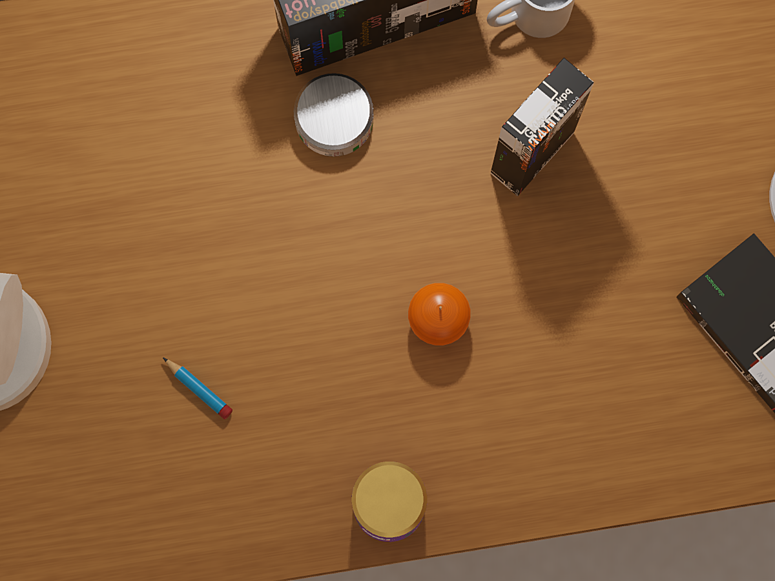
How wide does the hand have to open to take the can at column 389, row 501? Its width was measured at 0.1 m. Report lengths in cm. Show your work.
True span ≈ 10.0 cm (given)
Answer: 10.0 cm
